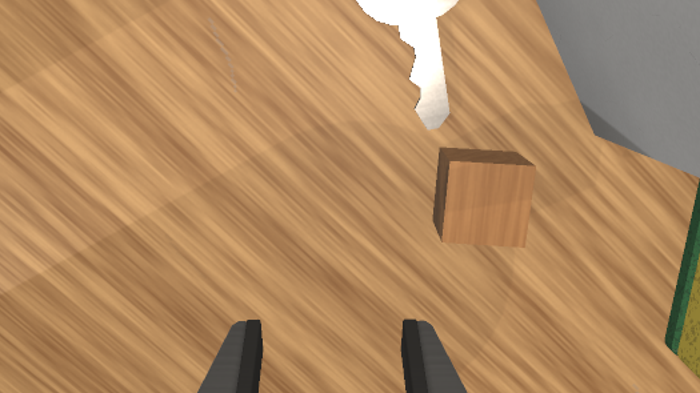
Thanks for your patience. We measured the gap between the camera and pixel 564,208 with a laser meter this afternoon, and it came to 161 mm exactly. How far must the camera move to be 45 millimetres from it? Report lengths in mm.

116 millimetres

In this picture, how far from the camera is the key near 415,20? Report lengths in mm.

147 millimetres

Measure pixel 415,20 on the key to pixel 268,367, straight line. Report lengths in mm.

96 millimetres

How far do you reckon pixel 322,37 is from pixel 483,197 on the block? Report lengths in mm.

53 millimetres

